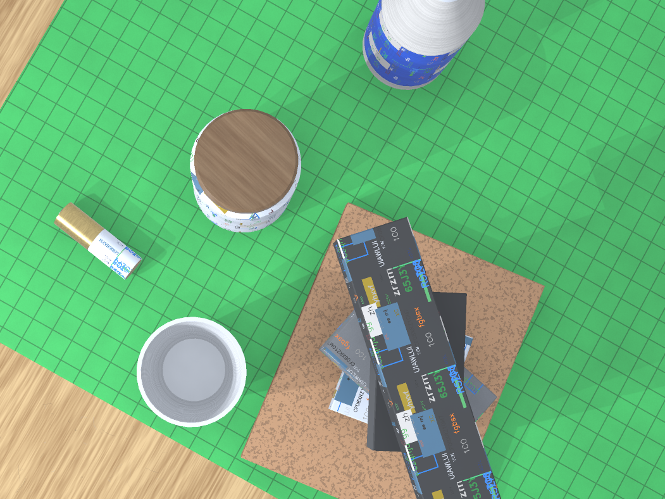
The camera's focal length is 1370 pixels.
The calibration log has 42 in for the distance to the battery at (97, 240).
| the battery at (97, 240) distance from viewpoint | 42 in |
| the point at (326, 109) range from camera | 44 in |
